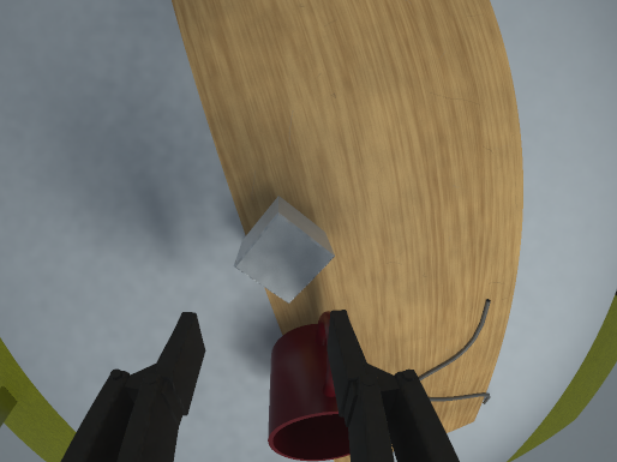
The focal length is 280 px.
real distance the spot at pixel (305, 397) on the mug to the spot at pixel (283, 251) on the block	86 mm
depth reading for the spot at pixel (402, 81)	149 mm
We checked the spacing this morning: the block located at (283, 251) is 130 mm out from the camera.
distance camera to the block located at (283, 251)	130 mm
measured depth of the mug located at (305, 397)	131 mm
